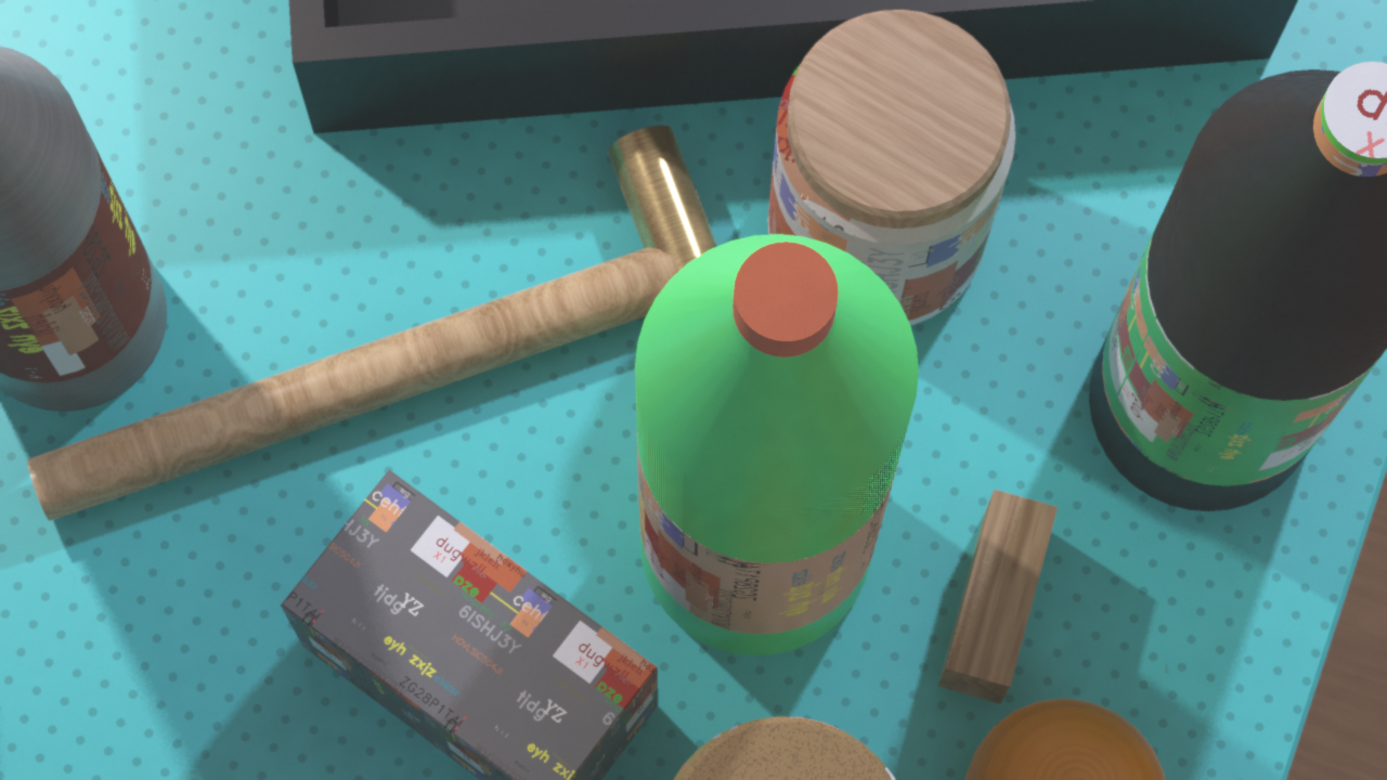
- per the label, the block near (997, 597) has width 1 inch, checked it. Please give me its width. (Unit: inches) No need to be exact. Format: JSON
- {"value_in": 1}
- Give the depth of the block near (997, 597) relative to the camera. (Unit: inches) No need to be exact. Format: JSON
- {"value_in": 46}
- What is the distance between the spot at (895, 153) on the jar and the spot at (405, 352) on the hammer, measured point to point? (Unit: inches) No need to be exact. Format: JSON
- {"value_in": 8}
